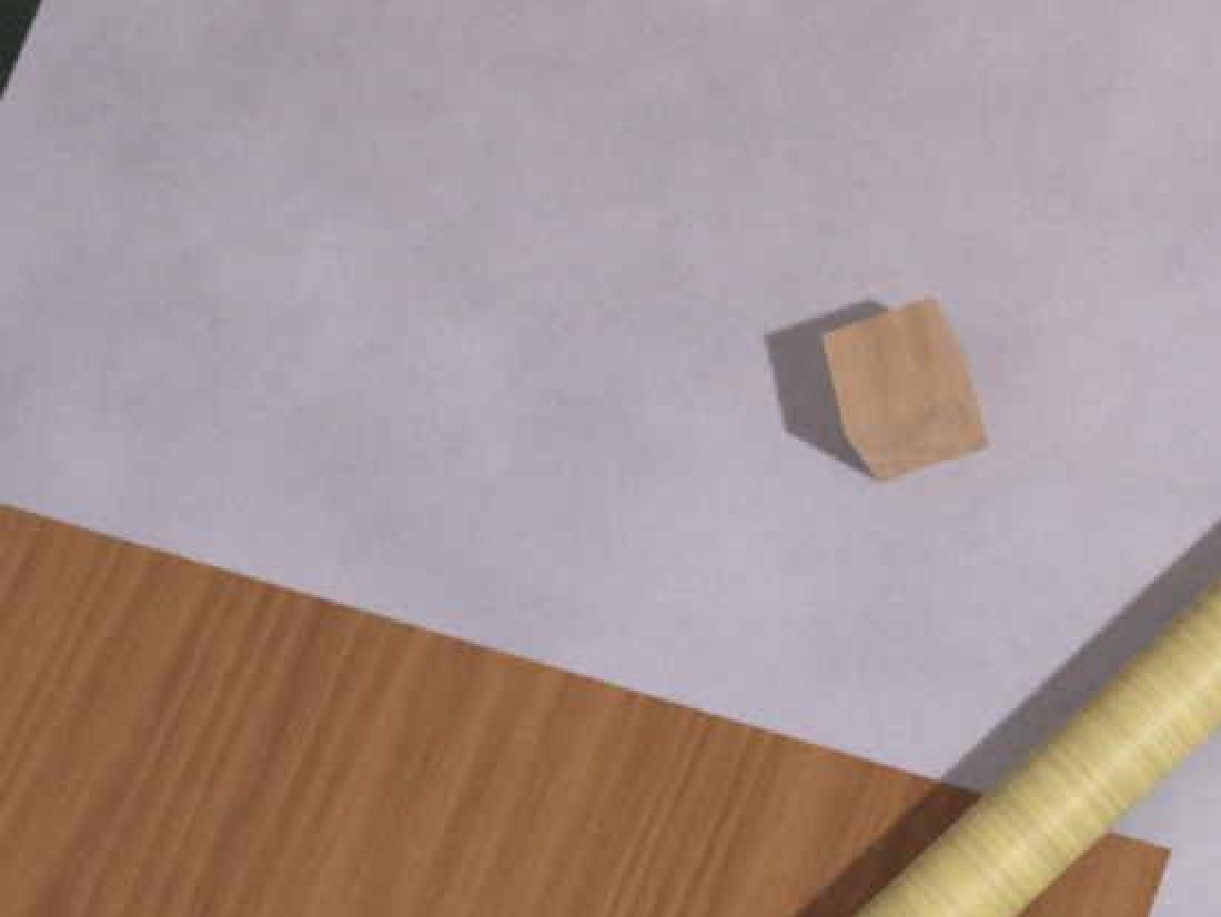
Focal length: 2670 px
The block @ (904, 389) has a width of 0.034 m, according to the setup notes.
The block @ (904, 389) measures 0.034 m across.
